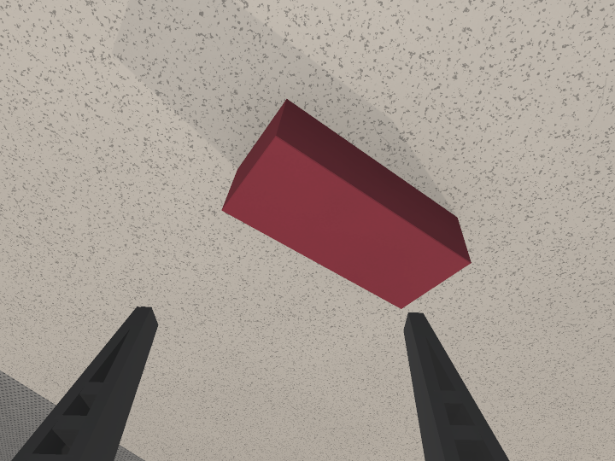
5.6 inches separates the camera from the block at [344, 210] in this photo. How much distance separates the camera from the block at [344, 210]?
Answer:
The stated value is 5.6 inches.
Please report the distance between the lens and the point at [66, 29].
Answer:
The depth is 5.4 inches.
